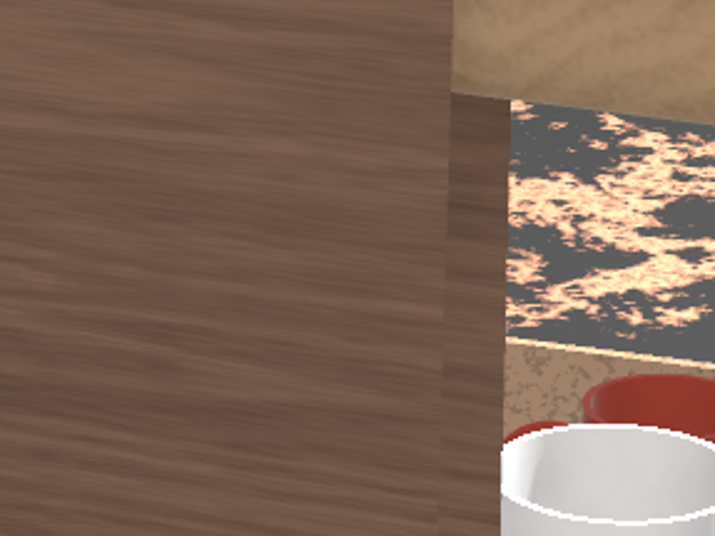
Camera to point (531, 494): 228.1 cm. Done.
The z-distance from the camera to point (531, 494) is 228.1 cm.
